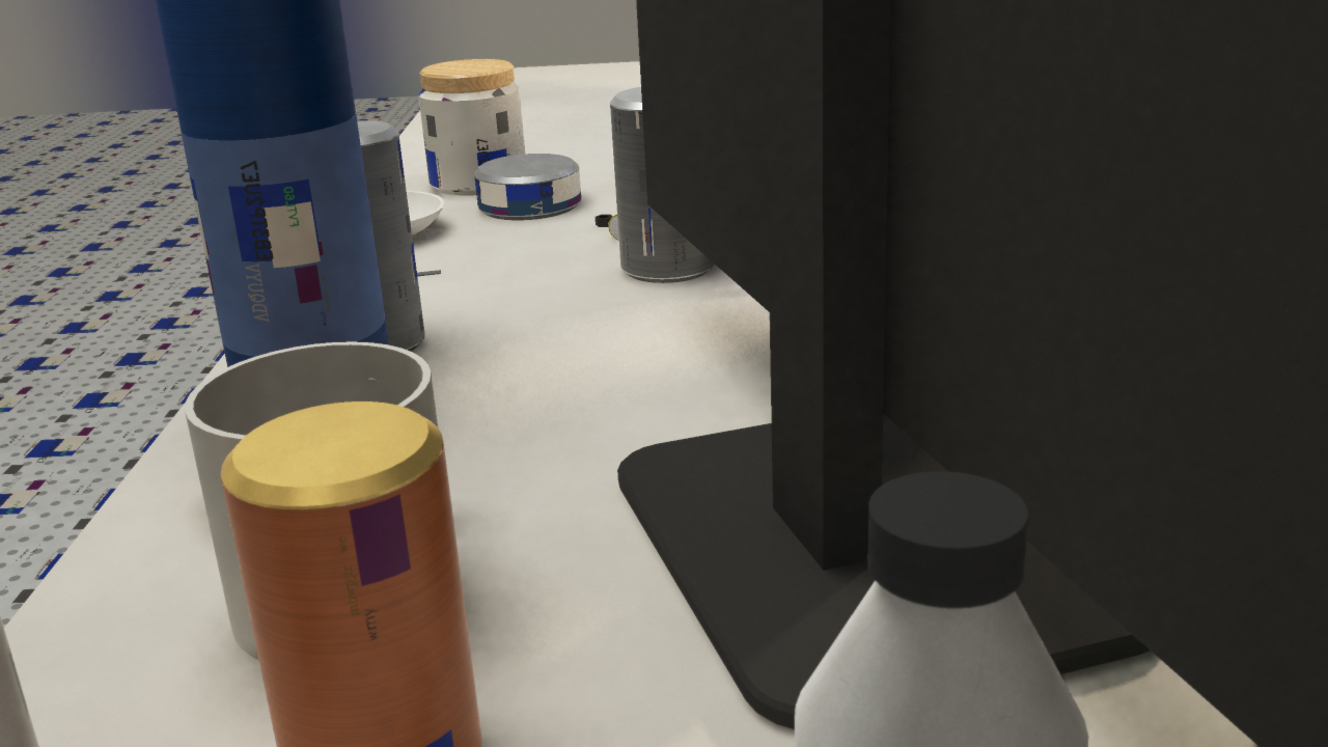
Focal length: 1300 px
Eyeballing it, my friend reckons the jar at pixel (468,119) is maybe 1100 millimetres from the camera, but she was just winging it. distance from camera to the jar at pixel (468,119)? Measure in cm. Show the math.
Actual span: about 8.4 cm
Edge pixels: (422, 131), (522, 122)
Span in the image = sqrt((522 - 422)^2 + (131 - 122)^2) = 100 px
Depth = focal length * actual span / span in the image = 1300 * 8.4 / 100 = 109.2 cm
